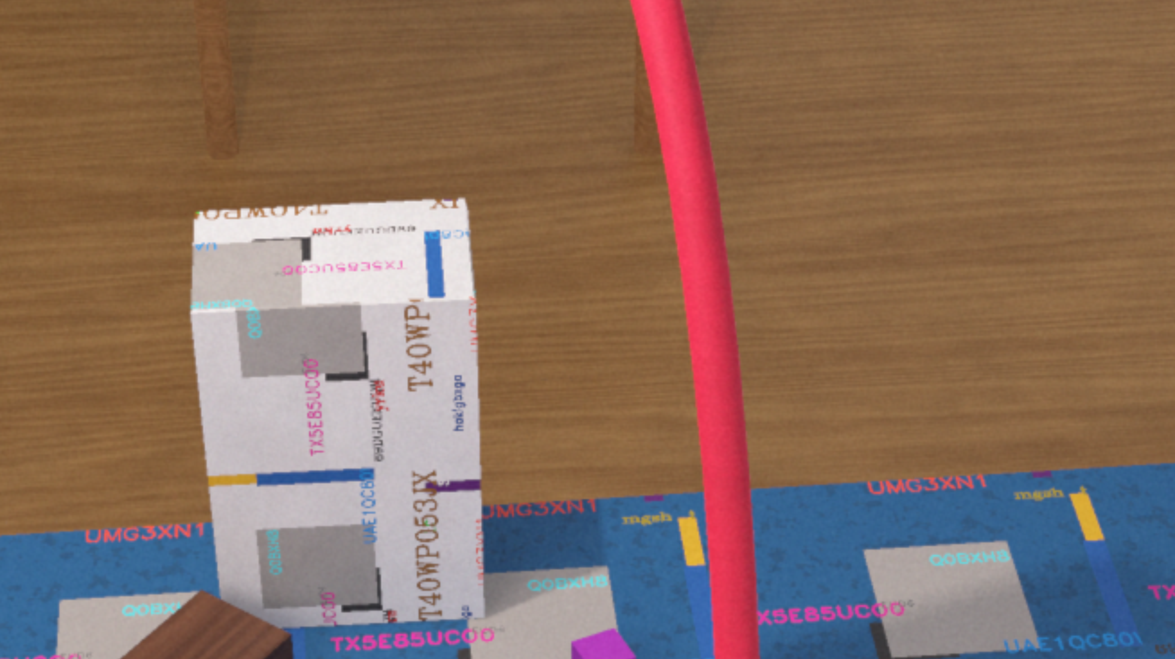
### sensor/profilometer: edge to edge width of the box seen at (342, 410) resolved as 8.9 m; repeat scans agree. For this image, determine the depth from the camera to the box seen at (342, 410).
1.101 m

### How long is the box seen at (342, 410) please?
0.172 m

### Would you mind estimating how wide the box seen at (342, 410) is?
About 0.104 m, going by the photo. Is 8.9 m a typo?

